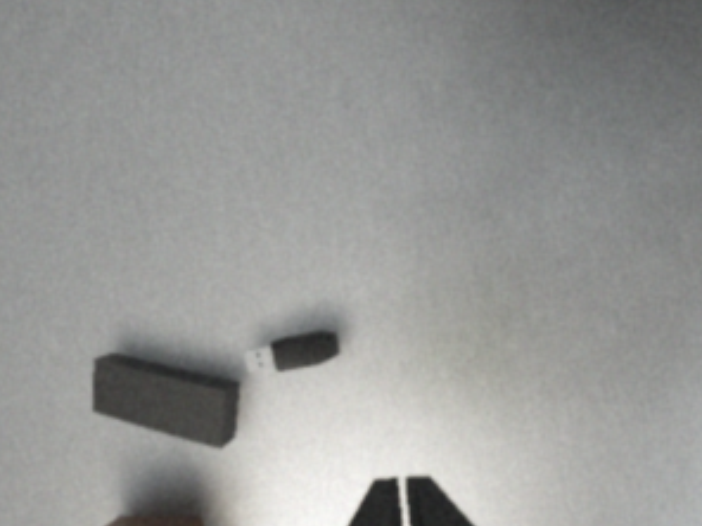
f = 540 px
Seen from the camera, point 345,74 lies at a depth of 19.5 centimetres.
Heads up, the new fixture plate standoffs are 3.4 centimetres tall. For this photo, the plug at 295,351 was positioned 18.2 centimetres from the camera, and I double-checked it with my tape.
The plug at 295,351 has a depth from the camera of 18.2 centimetres.
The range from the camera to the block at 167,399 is 19.1 centimetres.
